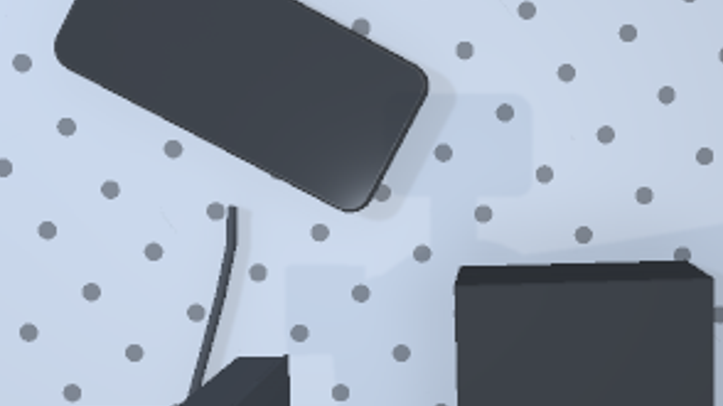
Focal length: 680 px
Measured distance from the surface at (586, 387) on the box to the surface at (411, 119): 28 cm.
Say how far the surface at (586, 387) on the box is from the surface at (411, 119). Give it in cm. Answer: Straight line: 28 centimeters.
